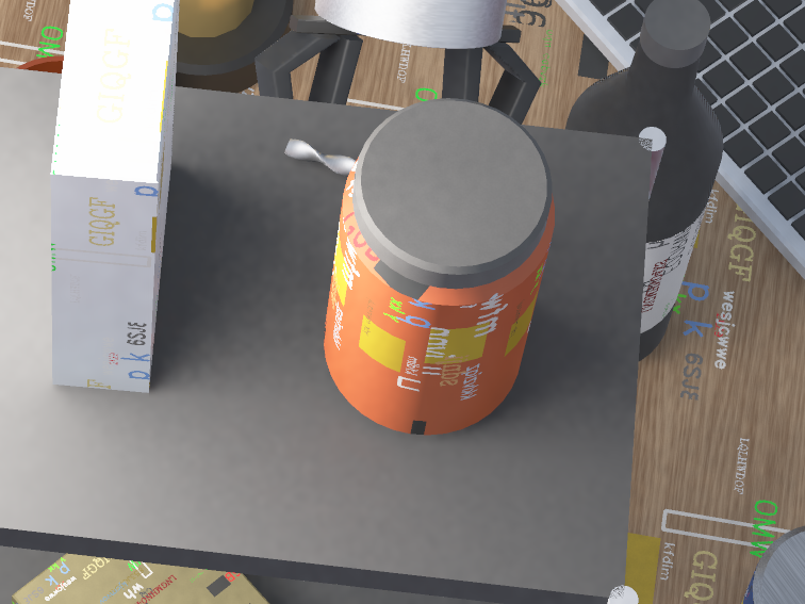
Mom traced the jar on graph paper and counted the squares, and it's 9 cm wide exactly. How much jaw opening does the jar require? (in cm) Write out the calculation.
Real span ≈ 9.0 cm (your figure)
No estimate is needed, so the answer is 9.0 cm.
